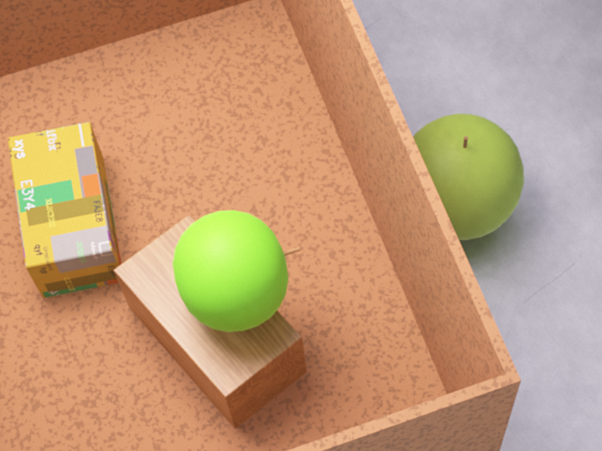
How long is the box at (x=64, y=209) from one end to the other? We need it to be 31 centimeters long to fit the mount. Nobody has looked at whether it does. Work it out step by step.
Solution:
Depth ≈ 84.0 cm
Edges: (50, 129), (78, 291)
Size in the image = √((78 − 50)² + (291 − 129)²) = 164 px
Focal length ≈ 1280 px
Real size = depth × size in the image ÷ focal length = 84.0 × 164 ÷ 1280 = 10.8 cm
